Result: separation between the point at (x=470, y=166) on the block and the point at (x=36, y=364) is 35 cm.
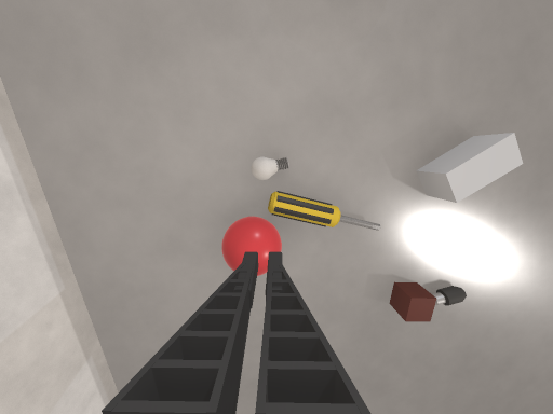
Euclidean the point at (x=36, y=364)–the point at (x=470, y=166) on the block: 35 cm
